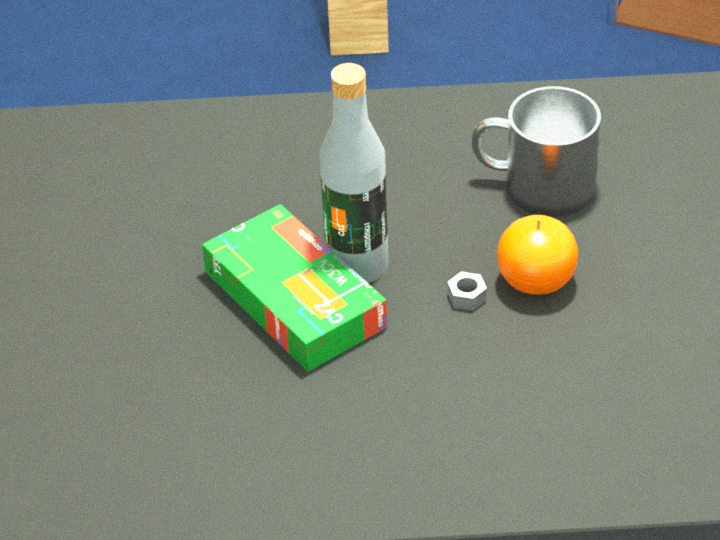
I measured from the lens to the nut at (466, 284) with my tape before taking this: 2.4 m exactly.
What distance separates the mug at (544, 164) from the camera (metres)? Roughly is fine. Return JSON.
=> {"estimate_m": 2.4}
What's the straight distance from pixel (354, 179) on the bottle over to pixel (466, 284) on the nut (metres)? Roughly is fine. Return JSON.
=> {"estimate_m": 0.2}
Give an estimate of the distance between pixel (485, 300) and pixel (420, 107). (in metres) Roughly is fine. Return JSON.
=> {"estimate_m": 0.4}
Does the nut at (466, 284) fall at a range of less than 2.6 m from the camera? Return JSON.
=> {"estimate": true}
